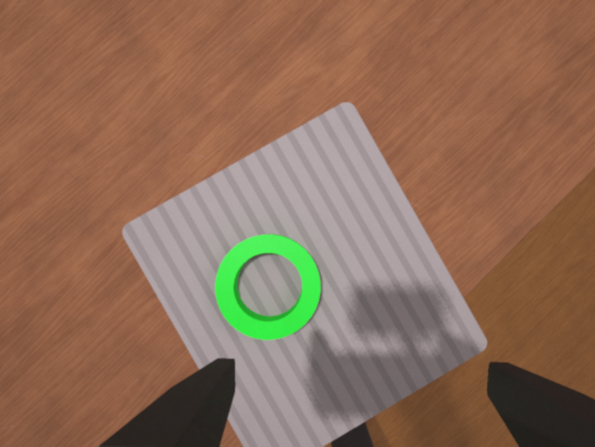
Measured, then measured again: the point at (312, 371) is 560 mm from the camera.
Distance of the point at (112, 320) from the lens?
About 566 mm.
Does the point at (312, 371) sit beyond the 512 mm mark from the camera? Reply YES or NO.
YES.
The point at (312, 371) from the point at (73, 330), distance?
About 392 mm.
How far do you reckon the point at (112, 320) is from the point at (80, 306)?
About 55 mm.
